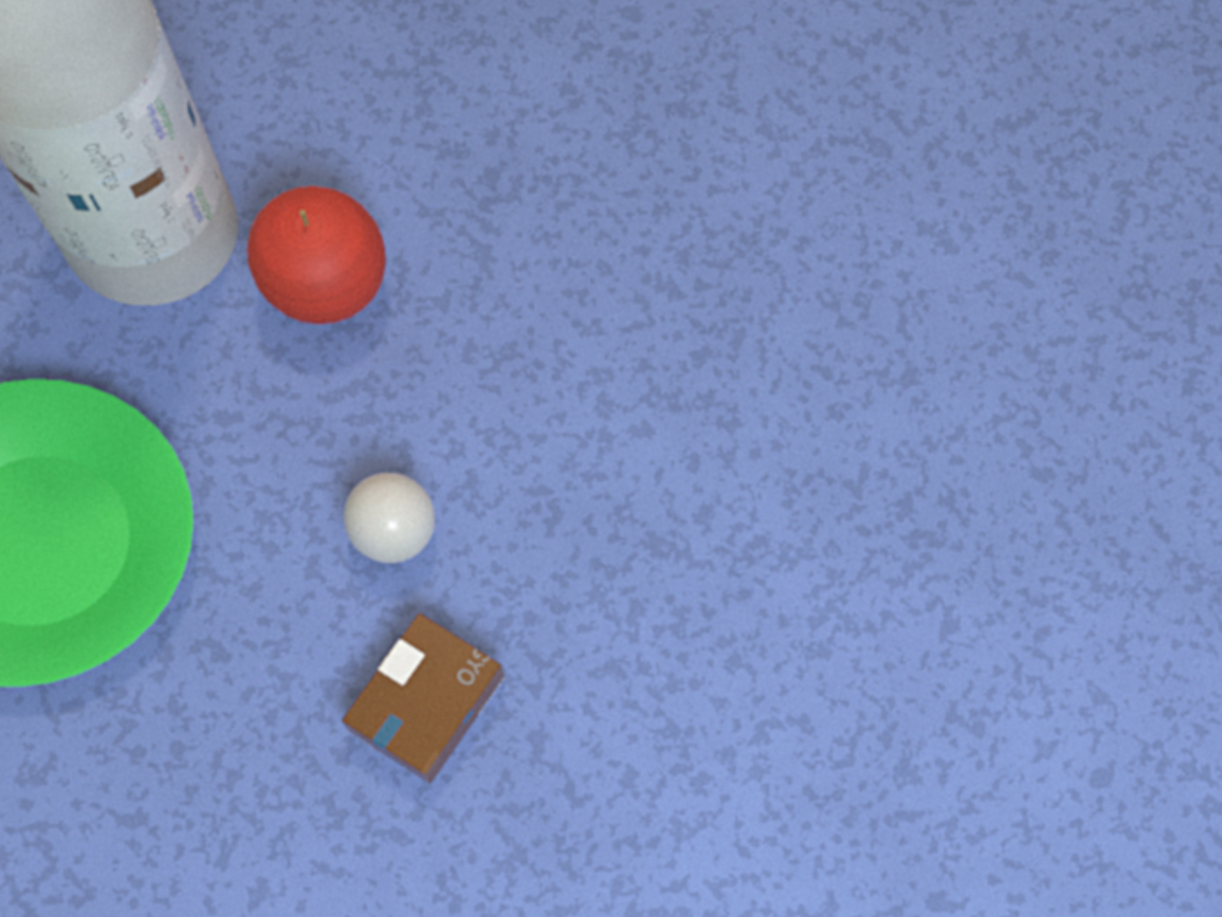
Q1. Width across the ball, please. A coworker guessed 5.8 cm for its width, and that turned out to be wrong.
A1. 4.1 cm

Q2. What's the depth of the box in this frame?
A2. 74.6 cm

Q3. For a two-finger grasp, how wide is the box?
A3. 5.1 cm

